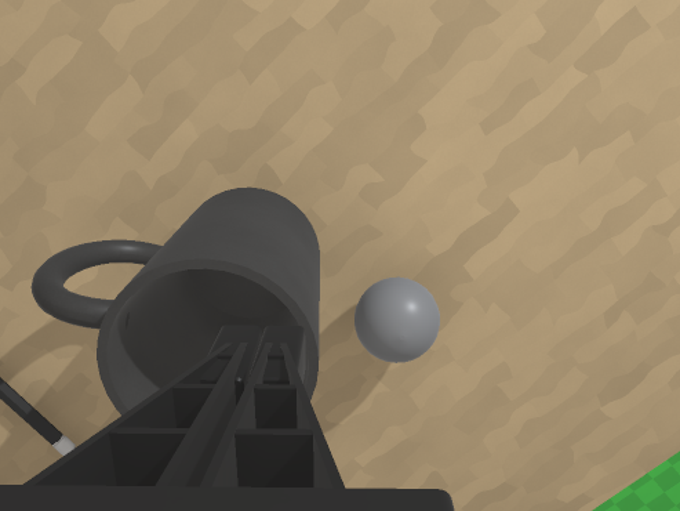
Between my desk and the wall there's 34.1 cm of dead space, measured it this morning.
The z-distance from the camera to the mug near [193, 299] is 27.6 cm.
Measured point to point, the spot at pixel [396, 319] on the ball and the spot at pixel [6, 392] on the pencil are 20 cm apart.
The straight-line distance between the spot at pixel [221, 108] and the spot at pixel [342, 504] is 23 cm.
